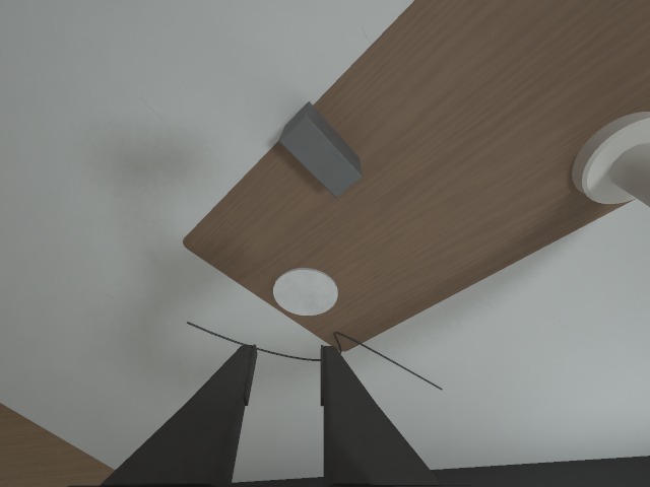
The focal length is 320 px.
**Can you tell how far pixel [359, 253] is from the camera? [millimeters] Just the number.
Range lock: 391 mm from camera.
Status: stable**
391

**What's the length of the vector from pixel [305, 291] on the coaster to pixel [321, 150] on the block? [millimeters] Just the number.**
217

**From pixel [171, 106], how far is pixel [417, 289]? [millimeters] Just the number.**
354

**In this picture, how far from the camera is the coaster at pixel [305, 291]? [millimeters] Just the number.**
428

